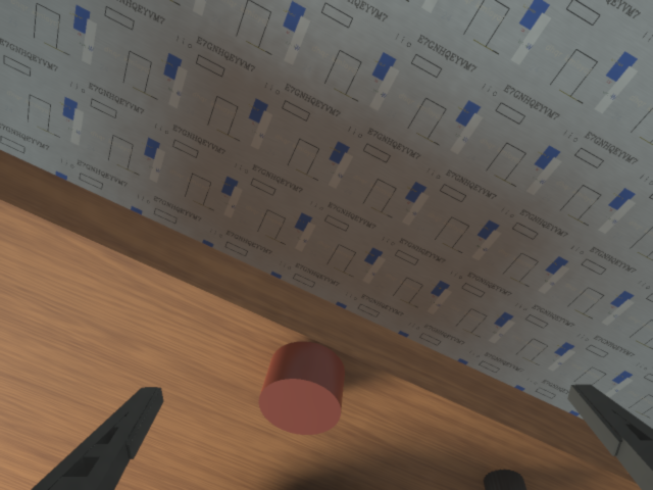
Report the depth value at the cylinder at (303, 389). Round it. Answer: 0.17 m
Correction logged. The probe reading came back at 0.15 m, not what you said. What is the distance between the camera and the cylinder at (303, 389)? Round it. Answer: 0.15 m
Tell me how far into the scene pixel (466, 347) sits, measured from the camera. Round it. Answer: 0.86 m
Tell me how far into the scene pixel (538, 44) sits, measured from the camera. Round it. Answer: 0.57 m
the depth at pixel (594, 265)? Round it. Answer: 0.73 m
